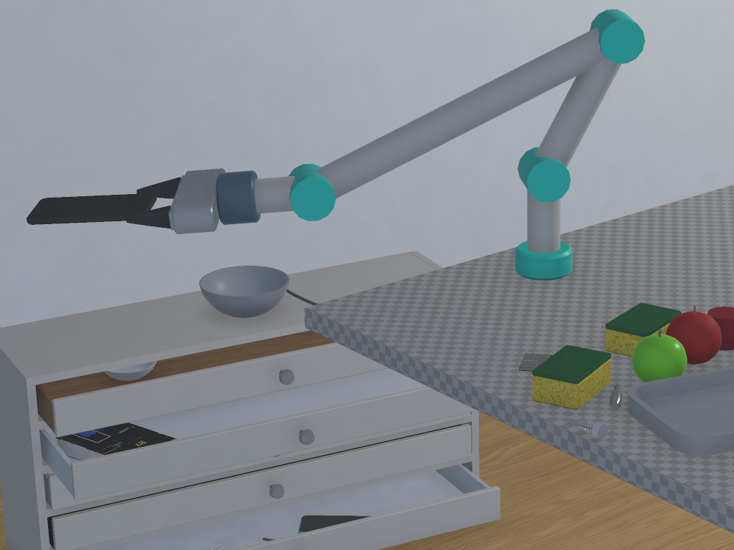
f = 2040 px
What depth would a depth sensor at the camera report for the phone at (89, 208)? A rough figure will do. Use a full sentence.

The camera sees the phone at (89, 208) at a depth of 2.7 m.

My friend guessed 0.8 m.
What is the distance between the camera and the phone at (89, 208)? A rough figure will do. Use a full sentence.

The camera depth at the phone at (89, 208) is 2.7 m.

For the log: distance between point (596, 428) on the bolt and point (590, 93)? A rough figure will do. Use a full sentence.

The 3D distance between point (596, 428) on the bolt and point (590, 93) comes to 0.6 m.

